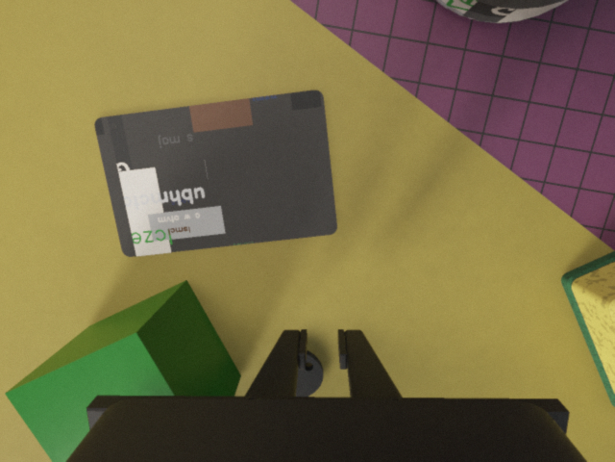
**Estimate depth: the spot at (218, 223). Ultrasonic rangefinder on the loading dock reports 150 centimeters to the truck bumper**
16 centimeters.

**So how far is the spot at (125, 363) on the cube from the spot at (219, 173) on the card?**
7.3 centimeters.

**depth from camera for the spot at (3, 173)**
15.9 centimeters.

